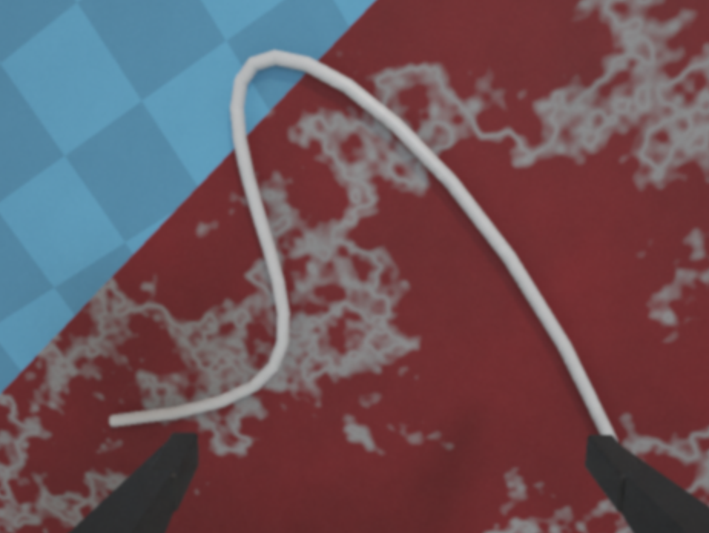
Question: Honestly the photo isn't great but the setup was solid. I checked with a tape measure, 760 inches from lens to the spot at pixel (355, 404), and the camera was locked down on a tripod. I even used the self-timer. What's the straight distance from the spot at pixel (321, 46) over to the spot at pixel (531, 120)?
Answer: Around 2.5 inches.

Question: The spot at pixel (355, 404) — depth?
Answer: I think there's been a mix-up: it looks like 8.6 inches, not 760 inches.

